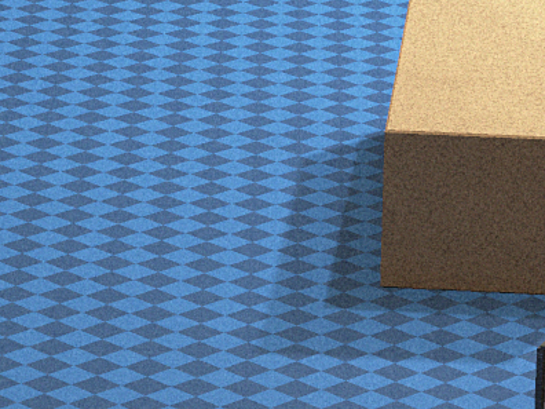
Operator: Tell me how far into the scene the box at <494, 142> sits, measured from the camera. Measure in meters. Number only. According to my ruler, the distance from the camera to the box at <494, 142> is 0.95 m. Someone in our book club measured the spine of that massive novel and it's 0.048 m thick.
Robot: 0.95
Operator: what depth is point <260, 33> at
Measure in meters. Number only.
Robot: 1.16
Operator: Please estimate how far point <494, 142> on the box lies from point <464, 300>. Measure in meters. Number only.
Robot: 0.04
